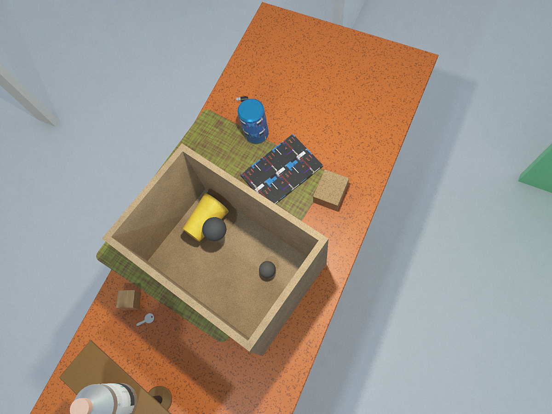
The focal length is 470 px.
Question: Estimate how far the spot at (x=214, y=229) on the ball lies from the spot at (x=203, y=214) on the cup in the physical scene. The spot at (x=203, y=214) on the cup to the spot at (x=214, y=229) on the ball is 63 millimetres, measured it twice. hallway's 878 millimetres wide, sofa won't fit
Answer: 63 millimetres

